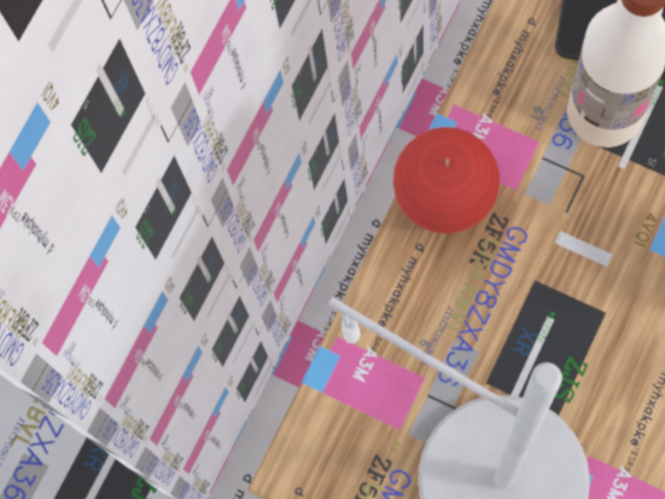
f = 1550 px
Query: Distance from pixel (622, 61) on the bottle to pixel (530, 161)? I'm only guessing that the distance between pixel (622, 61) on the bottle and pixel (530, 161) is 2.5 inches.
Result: 6.5 inches.
